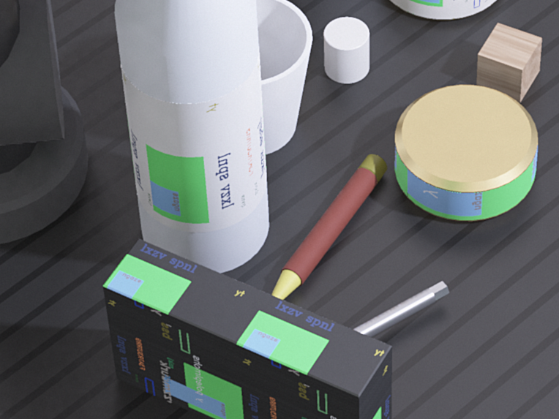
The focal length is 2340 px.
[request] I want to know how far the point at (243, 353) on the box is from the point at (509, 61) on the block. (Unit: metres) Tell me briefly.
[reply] Roughly 0.3 meters.
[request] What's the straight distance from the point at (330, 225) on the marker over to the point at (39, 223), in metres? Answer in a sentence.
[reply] My estimate is 0.17 meters.
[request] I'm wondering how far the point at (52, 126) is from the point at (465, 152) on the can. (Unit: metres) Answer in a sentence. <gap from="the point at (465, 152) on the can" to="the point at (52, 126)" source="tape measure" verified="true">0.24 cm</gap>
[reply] Roughly 0.24 meters. The 0.24 cm figure must have the wrong number or unit.
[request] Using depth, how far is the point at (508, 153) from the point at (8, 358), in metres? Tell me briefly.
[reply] Close to 0.32 meters.
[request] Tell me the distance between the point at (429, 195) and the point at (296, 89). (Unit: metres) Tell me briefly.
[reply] Approximately 0.1 meters.
